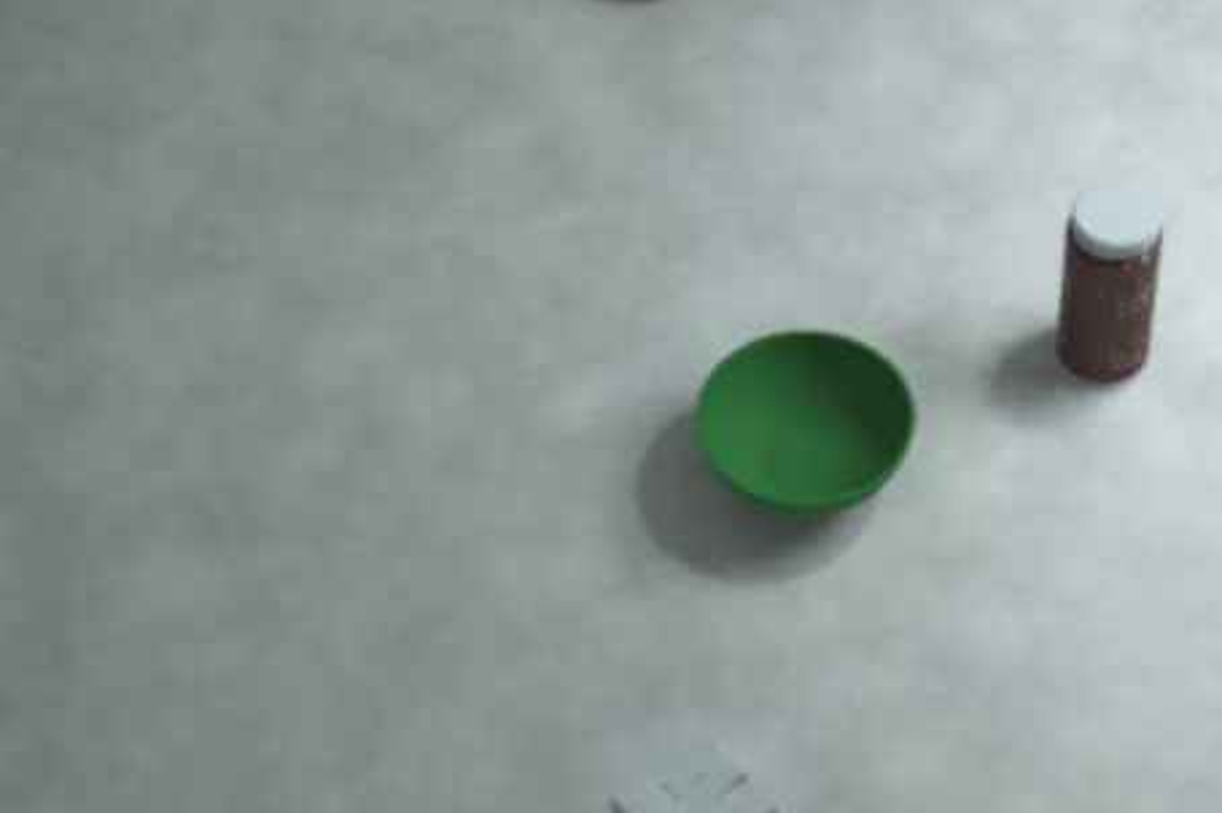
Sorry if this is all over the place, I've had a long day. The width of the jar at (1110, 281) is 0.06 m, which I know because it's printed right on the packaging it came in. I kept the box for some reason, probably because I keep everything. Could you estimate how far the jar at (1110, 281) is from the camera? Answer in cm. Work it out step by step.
Actual size = 6.0 cm (your figure)
Endpoints: (1061, 278), (1155, 285)
Size in pixels = sqrt((1155 - 1061)^2 + (285 - 278)^2) = 94 px
Focal length: about 3570 px
Depth = focal length * actual size / size in pixels = 3570 * 6.0 / 94 = 227.9 cm
